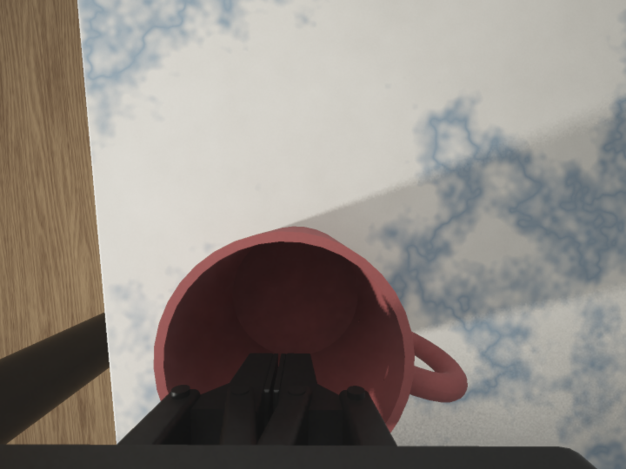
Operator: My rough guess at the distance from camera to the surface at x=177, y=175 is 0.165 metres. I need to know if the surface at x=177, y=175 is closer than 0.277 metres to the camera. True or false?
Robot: True.
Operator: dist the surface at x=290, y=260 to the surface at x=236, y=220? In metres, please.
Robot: 0.04 metres.
